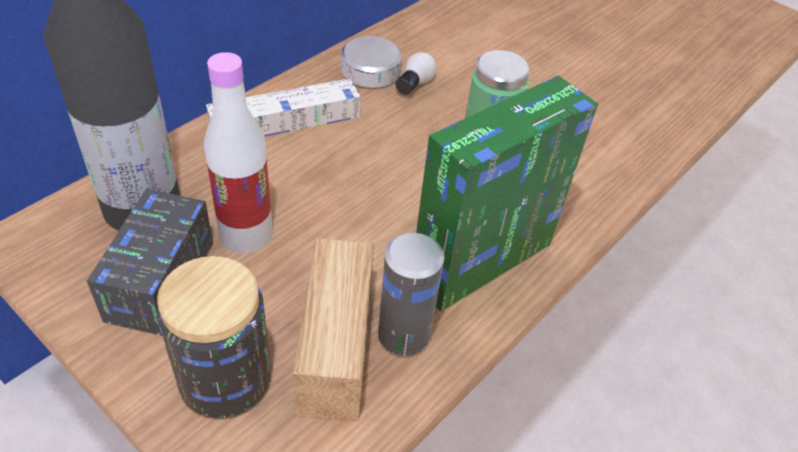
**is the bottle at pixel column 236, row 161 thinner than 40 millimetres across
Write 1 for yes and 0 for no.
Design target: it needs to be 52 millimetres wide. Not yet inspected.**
0

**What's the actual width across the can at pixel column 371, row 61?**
about 81 millimetres

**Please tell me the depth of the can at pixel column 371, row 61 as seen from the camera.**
about 1006 millimetres

